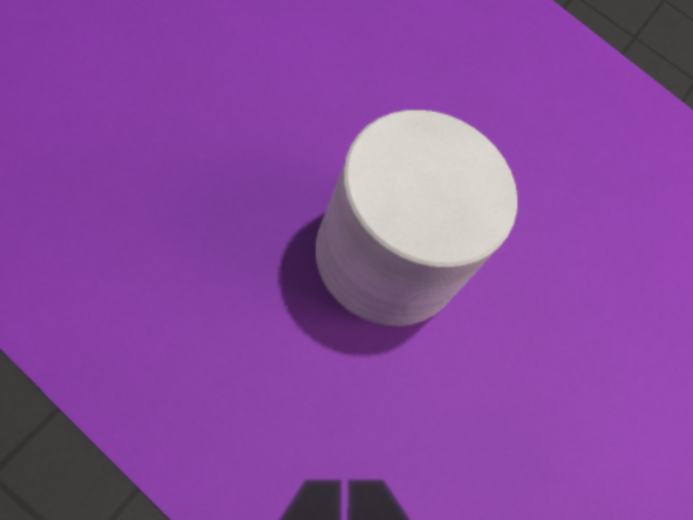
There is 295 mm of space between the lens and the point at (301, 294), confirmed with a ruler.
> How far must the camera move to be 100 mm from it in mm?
195 mm.
